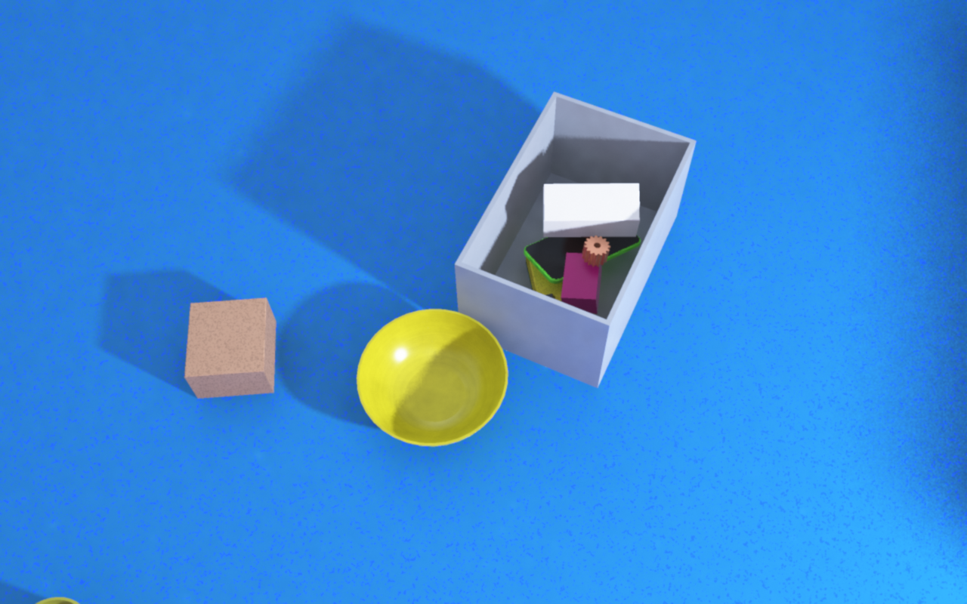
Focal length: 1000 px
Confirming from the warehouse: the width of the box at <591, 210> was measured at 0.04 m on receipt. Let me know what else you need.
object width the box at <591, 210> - 0.04 m
